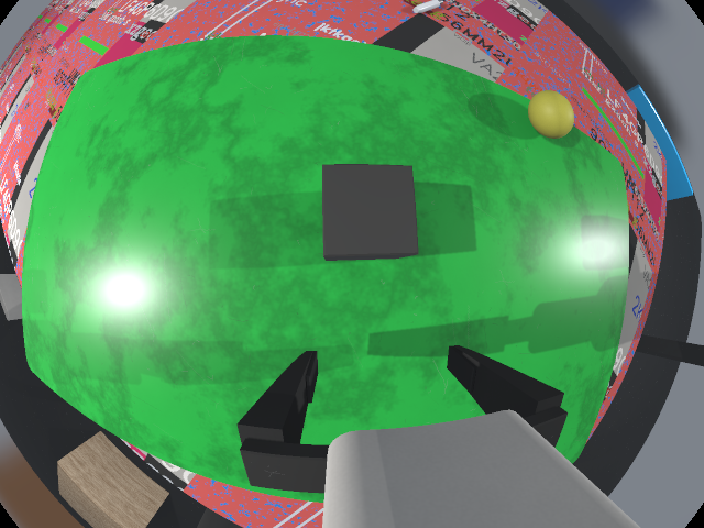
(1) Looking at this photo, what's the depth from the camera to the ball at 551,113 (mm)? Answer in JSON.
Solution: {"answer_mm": 140}
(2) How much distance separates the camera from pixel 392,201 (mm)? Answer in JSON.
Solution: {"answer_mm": 117}
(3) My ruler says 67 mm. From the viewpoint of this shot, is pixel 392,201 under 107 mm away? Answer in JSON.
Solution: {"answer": true}
